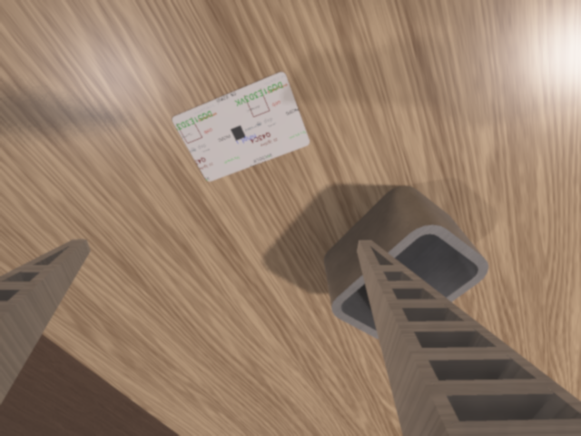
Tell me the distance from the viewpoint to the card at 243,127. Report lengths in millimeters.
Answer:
235
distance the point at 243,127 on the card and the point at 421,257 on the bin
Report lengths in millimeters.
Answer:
191
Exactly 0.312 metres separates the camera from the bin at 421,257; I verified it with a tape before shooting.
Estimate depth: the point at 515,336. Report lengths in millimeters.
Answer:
391
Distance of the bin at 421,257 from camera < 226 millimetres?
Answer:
no
